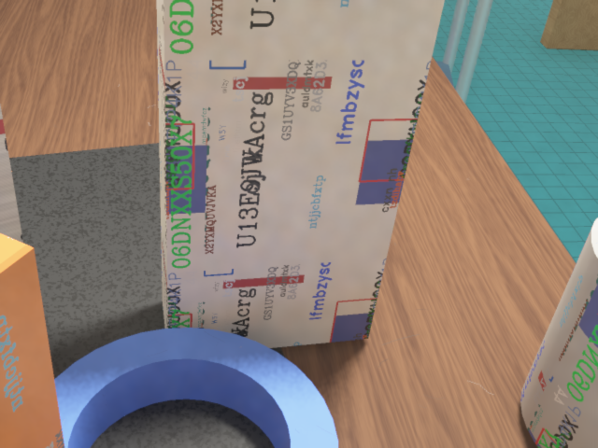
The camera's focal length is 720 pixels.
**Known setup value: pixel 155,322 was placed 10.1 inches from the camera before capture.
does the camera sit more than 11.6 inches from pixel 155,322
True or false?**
False

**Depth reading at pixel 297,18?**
7.1 inches

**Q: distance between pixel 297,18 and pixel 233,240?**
2.8 inches

